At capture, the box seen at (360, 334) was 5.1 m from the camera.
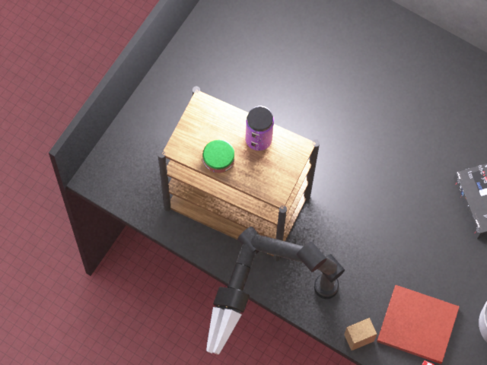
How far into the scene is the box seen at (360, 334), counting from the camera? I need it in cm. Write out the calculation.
Depth ~ 510.0 cm (as stated)
There's nothing to calculate: the depth is 510.0 cm.
